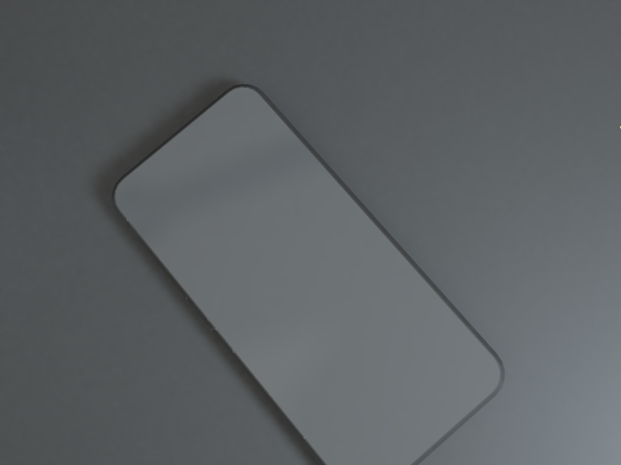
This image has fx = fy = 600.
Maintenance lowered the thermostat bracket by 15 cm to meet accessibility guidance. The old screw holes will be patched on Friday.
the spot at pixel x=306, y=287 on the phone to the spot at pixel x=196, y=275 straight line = 4 cm
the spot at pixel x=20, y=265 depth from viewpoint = 22 cm
